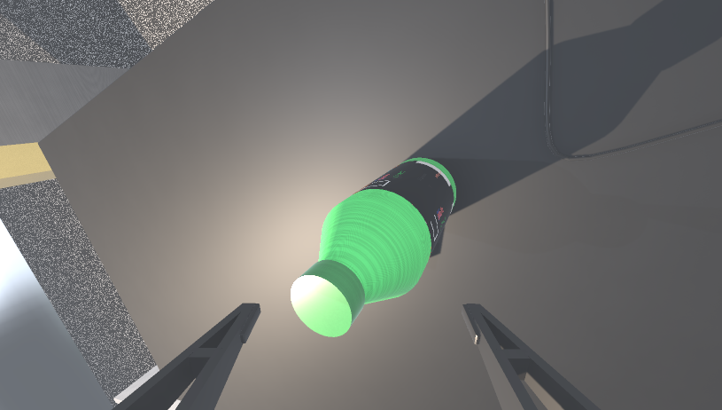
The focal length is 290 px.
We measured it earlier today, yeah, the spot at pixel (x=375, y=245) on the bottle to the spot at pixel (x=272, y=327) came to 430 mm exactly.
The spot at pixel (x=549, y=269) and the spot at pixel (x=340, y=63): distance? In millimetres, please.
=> ~299 mm
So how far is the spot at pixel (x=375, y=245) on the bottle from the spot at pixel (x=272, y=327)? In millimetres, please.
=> 430 mm
